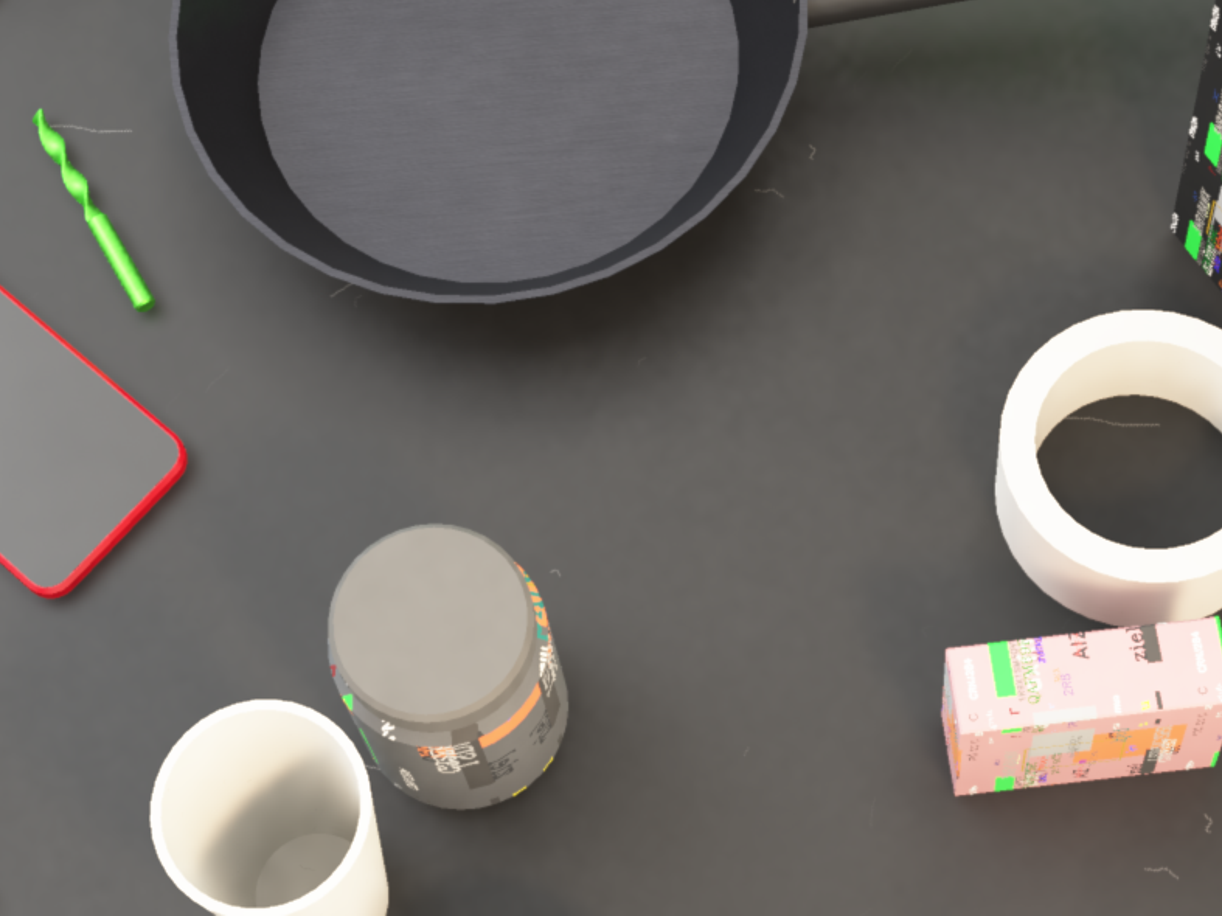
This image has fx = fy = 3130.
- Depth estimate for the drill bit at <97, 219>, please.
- Roughly 1194 mm
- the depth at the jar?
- Roughly 1000 mm
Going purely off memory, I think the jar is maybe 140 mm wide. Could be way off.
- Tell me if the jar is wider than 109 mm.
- No
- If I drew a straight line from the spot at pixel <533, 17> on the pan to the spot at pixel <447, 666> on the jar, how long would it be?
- Roughly 308 mm
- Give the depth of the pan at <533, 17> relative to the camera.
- Roughly 1212 mm
